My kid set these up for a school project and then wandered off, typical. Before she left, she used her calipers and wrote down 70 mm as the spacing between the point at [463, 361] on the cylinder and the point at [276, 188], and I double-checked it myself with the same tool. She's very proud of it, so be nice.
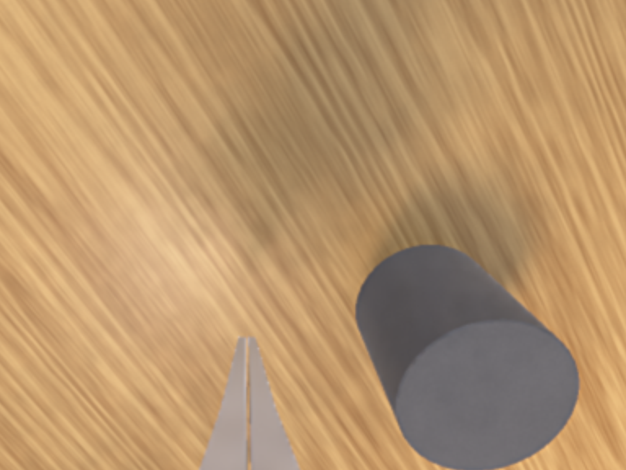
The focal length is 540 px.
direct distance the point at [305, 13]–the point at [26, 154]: 88 mm
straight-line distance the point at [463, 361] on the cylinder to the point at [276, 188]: 70 mm
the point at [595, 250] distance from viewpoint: 183 mm
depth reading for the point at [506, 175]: 171 mm
